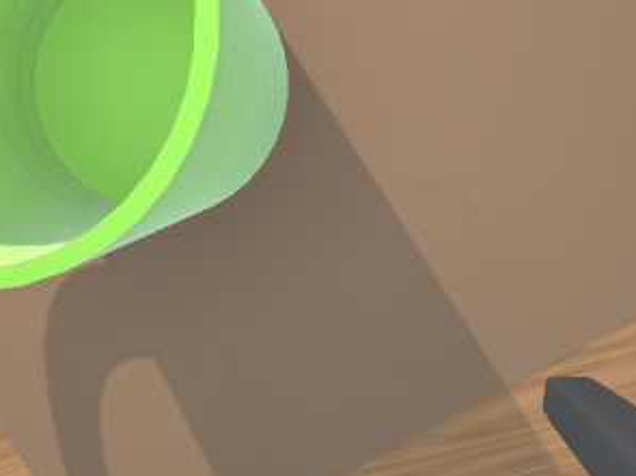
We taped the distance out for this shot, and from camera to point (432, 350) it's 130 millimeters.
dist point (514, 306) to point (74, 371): 91 millimeters
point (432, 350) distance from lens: 130 millimeters
